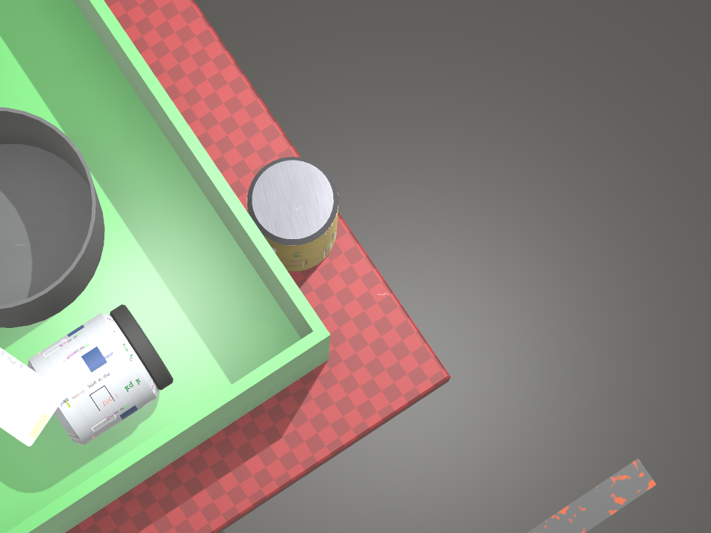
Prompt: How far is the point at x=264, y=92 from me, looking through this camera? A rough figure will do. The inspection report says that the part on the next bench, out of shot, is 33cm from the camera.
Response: 240cm.

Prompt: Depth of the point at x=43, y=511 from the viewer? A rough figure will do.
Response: 148cm.

